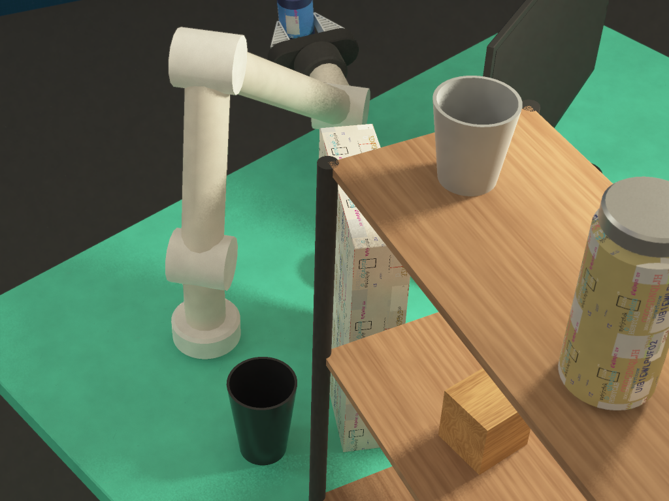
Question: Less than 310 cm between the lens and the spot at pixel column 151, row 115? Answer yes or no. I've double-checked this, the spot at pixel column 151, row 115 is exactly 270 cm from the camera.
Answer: Yes.

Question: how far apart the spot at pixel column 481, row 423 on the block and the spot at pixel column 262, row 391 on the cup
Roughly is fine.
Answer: 31 cm

